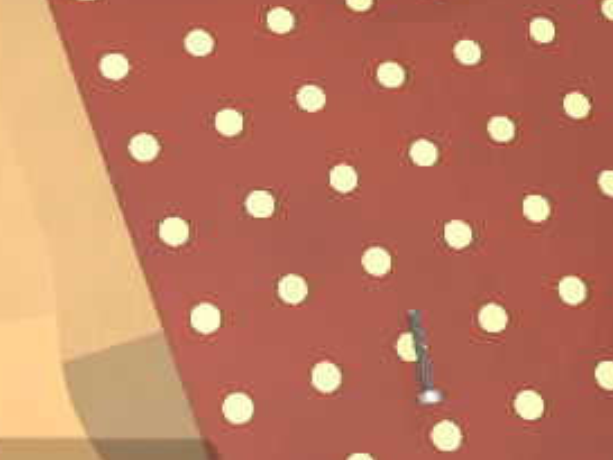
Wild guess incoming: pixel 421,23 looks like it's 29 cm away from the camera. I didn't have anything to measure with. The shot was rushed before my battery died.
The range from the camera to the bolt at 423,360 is 22.6 cm.
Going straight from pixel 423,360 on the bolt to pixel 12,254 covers 11.4 cm.
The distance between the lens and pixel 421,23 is 26.1 cm.
